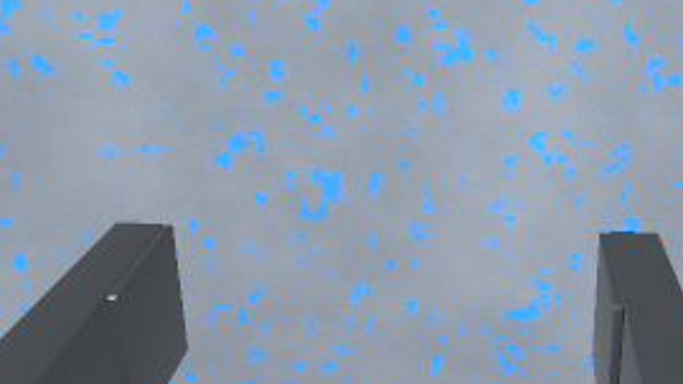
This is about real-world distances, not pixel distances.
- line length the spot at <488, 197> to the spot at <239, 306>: 0.08 m
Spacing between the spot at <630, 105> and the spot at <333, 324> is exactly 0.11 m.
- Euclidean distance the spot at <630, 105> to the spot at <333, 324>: 0.11 m
